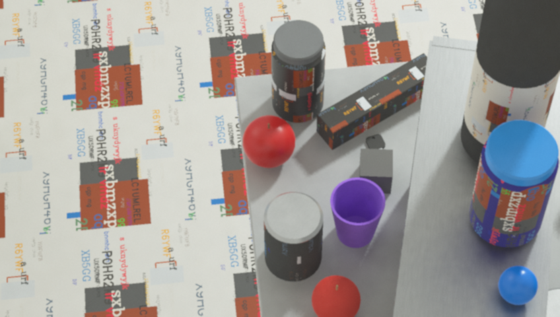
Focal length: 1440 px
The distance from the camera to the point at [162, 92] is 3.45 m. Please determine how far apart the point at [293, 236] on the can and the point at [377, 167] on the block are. 0.22 m
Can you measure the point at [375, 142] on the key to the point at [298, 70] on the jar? 0.19 m
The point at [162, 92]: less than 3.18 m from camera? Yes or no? no
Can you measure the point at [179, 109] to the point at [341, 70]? 1.18 m
